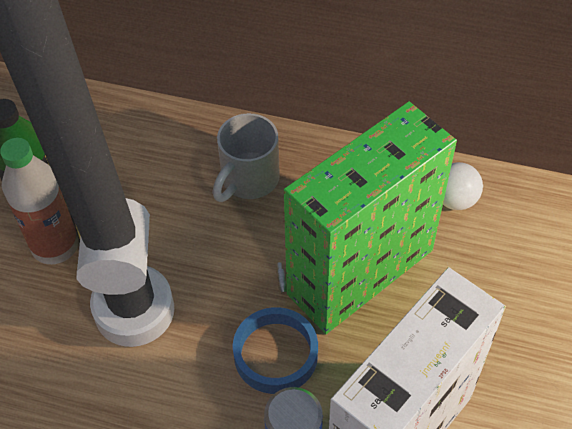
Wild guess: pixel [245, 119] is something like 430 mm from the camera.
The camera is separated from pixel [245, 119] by 1111 mm.
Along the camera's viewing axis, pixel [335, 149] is 1172 mm out.
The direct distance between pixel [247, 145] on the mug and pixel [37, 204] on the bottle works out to 284 mm.
